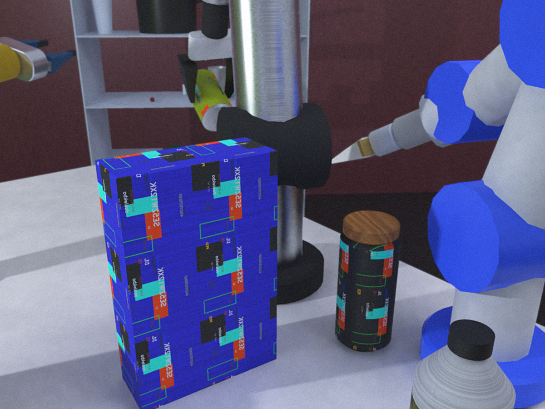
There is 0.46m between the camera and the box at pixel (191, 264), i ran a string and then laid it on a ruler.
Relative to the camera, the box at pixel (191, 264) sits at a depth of 0.46m.
